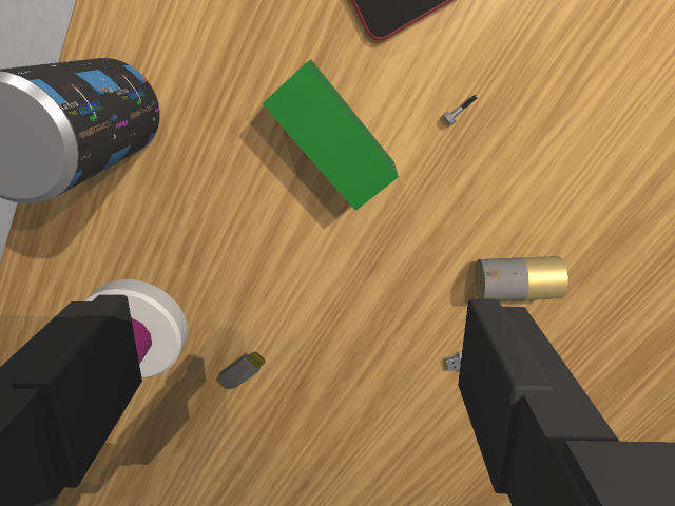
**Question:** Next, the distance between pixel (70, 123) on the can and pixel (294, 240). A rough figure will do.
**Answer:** It's about 0.19 m.

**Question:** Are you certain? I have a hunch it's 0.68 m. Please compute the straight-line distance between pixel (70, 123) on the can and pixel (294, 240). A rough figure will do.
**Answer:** About 0.19 m apart.

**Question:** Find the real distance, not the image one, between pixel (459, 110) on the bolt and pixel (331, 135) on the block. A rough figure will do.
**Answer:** Around 0.09 m.

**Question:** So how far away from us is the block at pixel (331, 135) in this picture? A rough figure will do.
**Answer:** It's roughly 0.31 m from the lens.

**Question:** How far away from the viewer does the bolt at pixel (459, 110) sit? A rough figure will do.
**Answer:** It's 0.34 m away.

